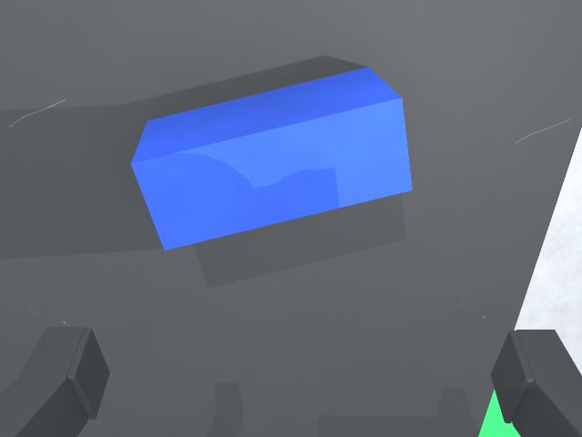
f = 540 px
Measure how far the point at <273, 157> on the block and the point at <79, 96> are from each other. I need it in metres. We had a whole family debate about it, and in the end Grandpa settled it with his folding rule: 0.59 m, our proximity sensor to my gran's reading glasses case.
0.097 m
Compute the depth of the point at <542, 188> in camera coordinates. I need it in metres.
0.286 m
